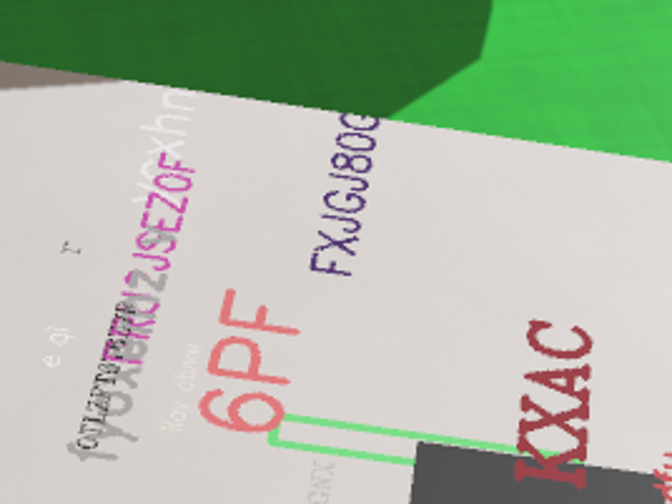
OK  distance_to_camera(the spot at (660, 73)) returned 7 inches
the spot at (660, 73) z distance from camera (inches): 7
